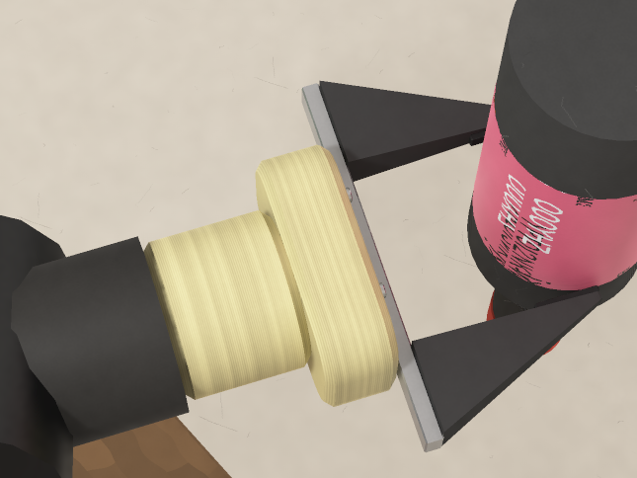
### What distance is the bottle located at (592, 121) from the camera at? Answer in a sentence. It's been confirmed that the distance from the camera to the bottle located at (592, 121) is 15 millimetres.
15 millimetres can't be right. It looks like about 513 millimetres.

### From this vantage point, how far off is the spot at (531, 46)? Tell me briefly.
521 millimetres.

